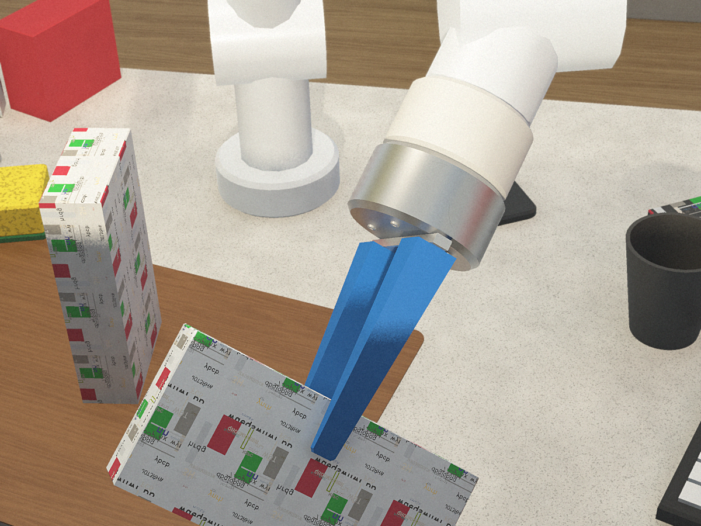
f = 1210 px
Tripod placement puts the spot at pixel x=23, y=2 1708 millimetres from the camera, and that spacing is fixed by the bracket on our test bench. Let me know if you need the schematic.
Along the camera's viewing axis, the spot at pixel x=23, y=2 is 1708 millimetres out.
